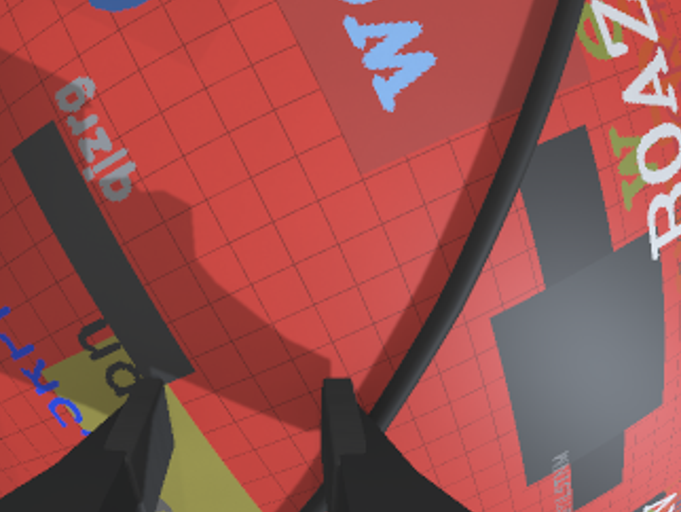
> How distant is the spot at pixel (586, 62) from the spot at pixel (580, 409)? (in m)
around 0.096 m
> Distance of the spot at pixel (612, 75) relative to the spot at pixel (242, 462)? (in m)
around 0.137 m
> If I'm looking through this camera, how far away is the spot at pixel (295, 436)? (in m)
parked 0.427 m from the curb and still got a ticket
around 0.107 m
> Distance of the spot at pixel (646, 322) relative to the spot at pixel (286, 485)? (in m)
around 0.115 m
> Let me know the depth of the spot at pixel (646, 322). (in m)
around 0.114 m
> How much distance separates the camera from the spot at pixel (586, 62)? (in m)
around 0.09 m
